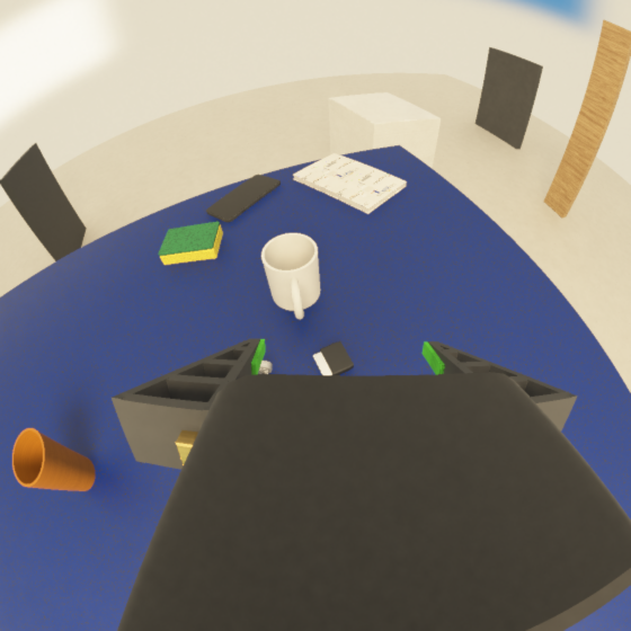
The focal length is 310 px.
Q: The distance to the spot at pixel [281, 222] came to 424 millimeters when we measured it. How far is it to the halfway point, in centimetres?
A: 21.2 centimeters
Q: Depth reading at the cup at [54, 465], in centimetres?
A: 17.7 centimeters
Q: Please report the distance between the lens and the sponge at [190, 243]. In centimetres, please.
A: 38 centimeters
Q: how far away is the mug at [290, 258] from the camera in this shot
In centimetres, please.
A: 34.3 centimeters
